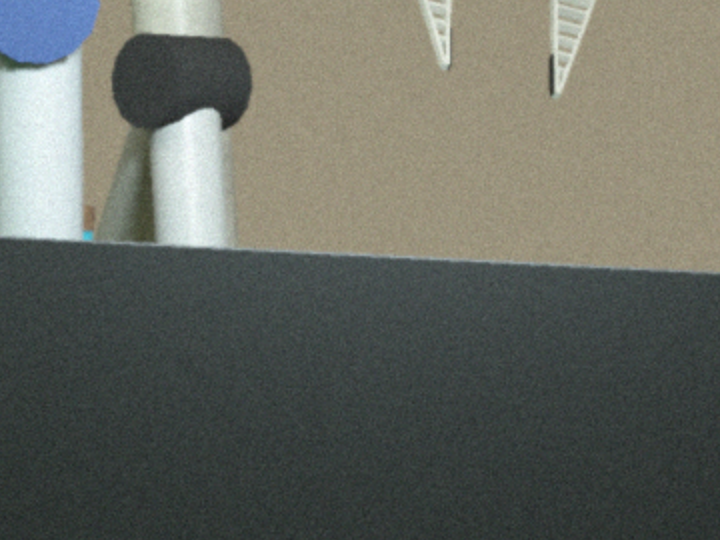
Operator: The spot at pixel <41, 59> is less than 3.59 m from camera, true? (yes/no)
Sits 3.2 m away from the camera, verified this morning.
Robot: yes
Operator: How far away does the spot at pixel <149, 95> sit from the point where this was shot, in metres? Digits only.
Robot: 3.43
